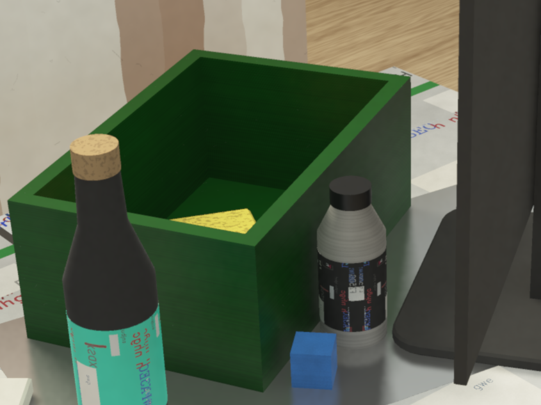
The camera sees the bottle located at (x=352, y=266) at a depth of 112.2 centimetres.
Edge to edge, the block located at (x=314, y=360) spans 3.3 centimetres.
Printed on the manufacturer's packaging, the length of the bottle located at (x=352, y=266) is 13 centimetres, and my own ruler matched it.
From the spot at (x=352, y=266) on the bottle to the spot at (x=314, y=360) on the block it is 7.5 centimetres.
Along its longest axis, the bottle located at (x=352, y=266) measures 13 centimetres.
